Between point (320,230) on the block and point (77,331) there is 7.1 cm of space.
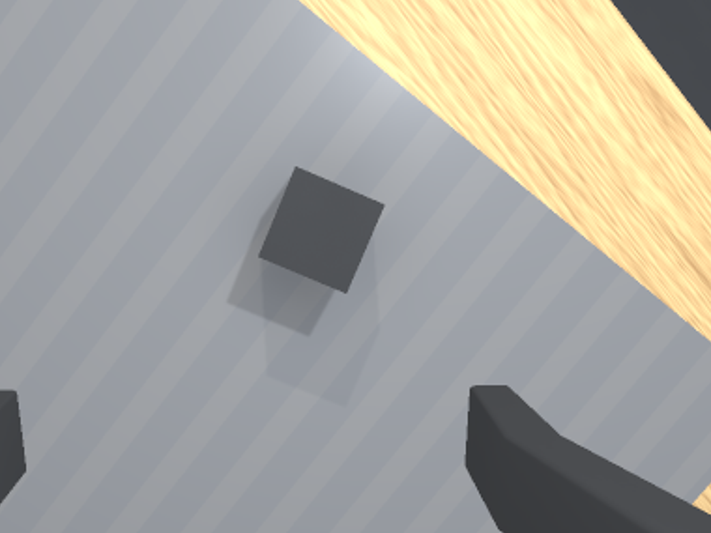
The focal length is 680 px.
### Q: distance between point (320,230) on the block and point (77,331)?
7.1 cm

